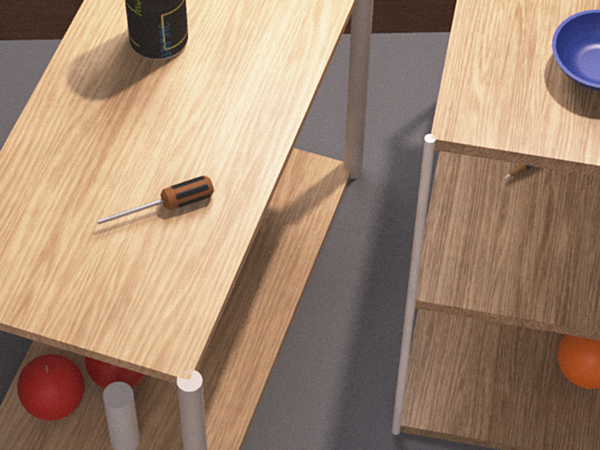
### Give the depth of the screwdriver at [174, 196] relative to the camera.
4.7 ft.

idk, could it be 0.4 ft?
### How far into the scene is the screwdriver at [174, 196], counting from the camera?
4.7 ft.

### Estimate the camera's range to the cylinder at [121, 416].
5.1 ft.

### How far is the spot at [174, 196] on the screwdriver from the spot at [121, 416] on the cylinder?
0.8 ft.

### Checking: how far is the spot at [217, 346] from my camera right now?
5.6 ft.

